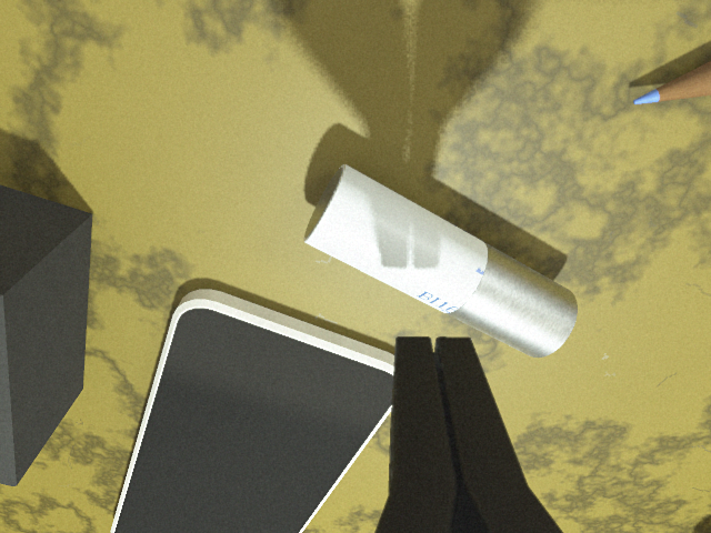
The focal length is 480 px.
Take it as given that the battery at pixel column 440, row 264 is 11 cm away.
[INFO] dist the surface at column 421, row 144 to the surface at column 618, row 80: 4.4 cm
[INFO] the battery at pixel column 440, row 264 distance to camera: 11 cm
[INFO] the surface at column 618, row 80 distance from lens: 10.5 cm
